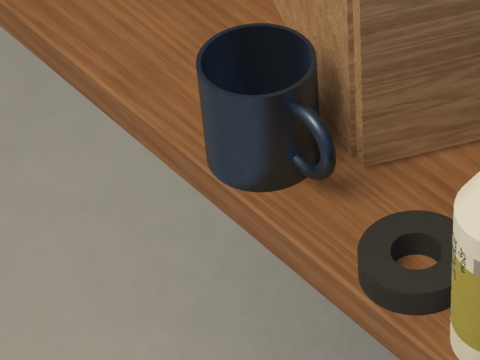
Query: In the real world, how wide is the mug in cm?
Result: around 7.5 cm
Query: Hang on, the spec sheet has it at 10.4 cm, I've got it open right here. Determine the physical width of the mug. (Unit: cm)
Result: 10.4 cm
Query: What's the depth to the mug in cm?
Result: around 143.9 cm
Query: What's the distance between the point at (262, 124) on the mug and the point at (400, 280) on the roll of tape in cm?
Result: around 18.9 cm
